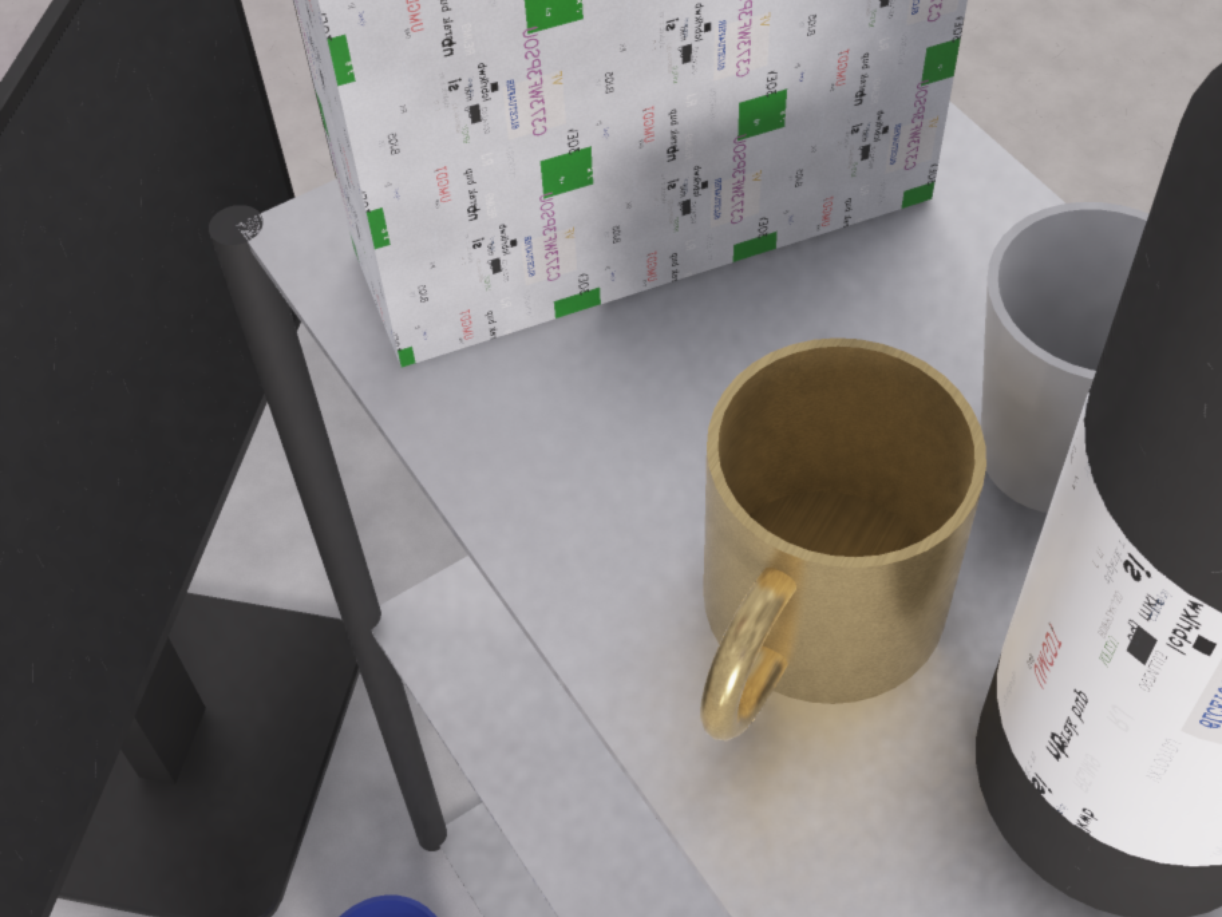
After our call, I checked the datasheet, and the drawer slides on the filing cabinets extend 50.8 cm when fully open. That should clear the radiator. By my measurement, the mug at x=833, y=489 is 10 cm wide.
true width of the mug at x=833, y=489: 10 cm
